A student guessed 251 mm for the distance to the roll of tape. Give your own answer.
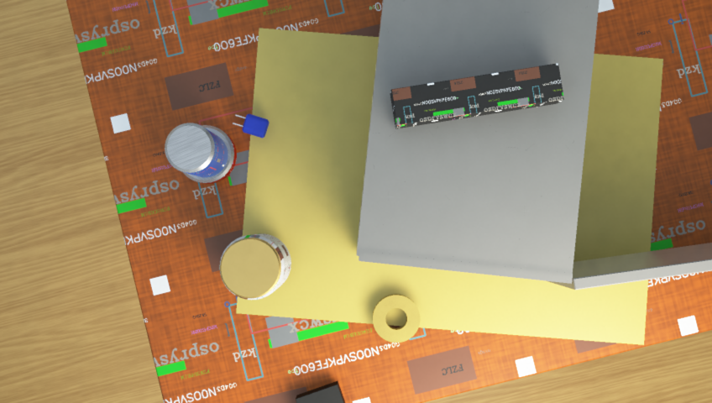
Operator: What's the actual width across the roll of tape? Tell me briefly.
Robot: I'd estimate 68 mm.
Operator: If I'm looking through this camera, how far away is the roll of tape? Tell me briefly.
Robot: Estimated at 1214 mm.
